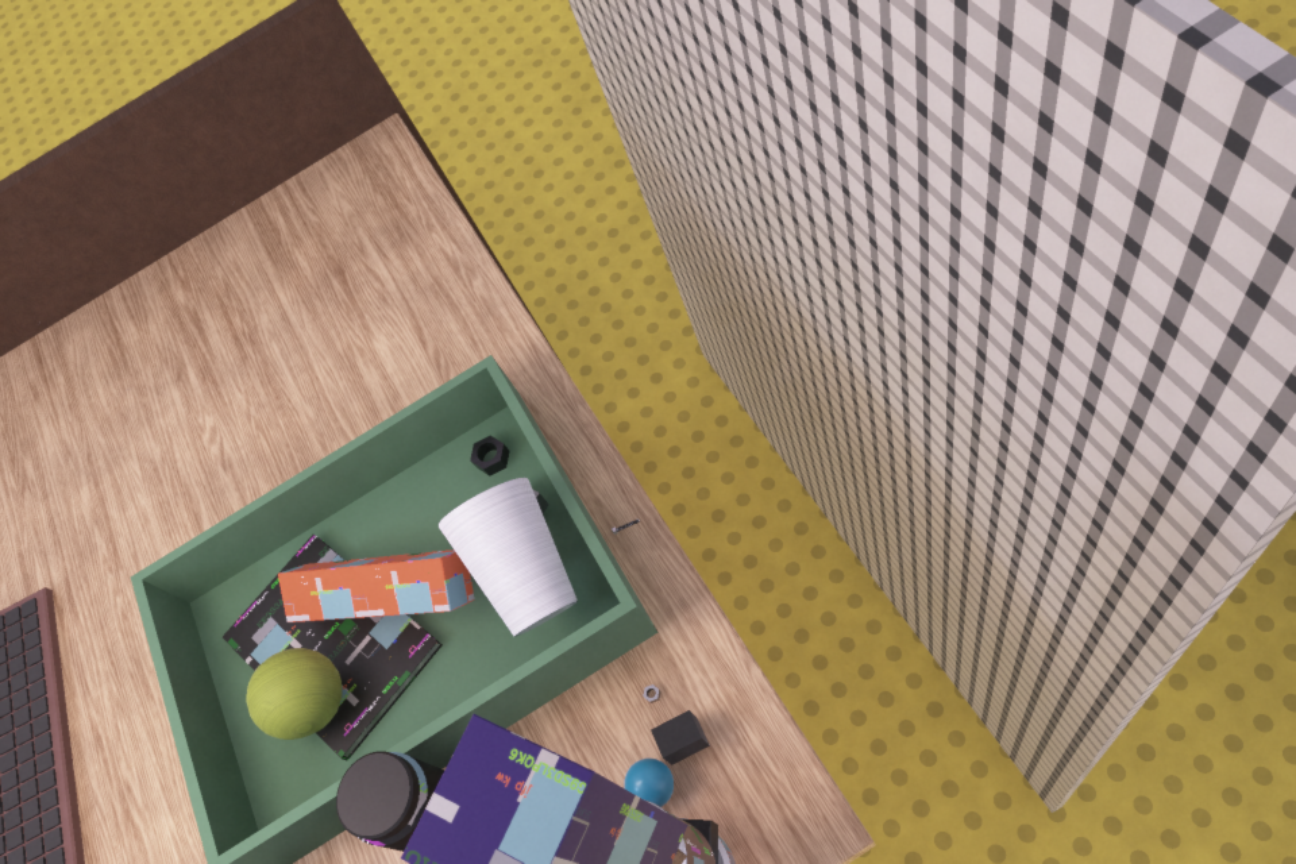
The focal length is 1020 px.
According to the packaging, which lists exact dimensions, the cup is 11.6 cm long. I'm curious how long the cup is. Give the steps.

True size = 11.6 cm (given)
No estimate is needed, so the answer is 11.6 cm.
